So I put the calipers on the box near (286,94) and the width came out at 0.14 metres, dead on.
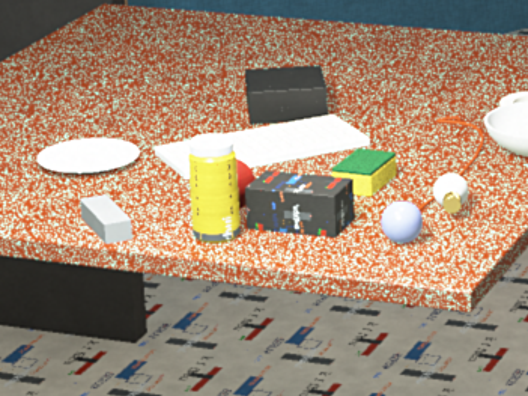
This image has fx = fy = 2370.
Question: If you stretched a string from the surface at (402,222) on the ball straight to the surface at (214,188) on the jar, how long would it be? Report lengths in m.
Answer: A string stretched from the surface at (402,222) on the ball to the surface at (214,188) on the jar would measure 0.3 metres.

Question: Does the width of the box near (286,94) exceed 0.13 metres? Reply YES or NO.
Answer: YES.

